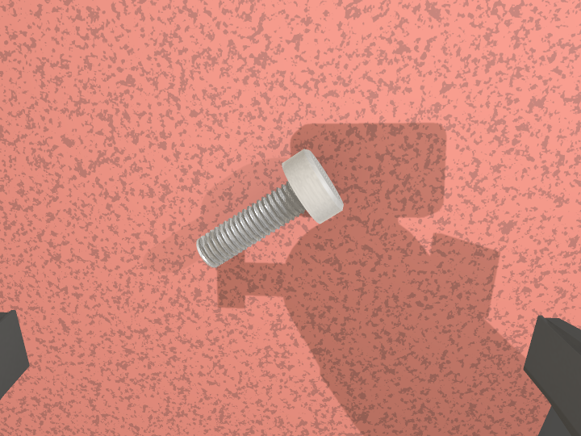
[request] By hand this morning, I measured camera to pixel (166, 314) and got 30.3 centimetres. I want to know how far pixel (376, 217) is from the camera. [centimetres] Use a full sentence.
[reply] In camera coordinates, pixel (376, 217) has a depth of 27.1 centimetres.
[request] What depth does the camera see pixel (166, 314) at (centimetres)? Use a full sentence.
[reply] The range from the camera to pixel (166, 314) is 30.3 centimetres.
